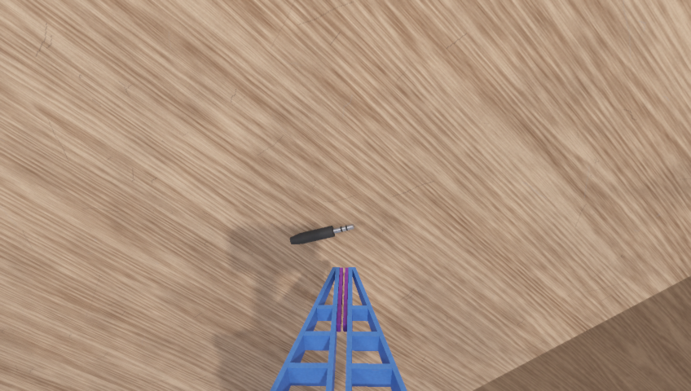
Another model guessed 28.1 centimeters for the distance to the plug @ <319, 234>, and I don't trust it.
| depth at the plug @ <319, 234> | 20.7 centimeters. |
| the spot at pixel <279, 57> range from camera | 16.3 centimeters. |
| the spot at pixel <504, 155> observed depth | 18.6 centimeters. |
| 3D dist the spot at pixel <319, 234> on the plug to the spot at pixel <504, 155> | 12.2 centimeters. |
